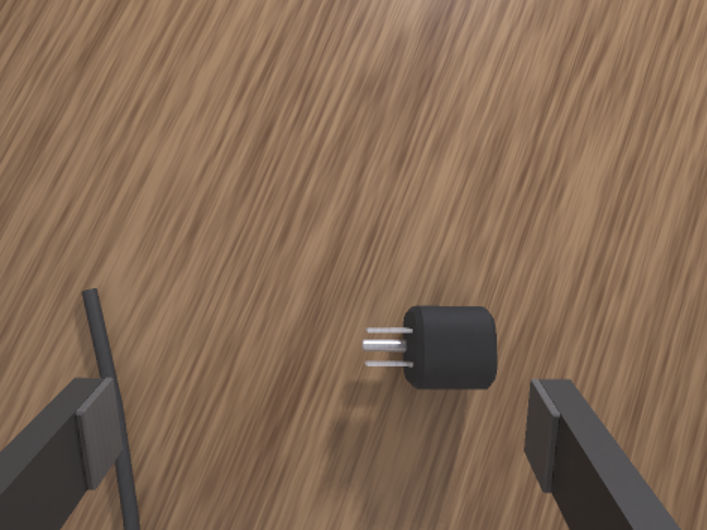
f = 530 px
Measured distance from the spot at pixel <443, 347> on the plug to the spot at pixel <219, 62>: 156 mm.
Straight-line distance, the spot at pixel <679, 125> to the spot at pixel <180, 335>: 248 mm.
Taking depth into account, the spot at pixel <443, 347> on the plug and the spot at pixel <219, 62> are 156 mm apart.
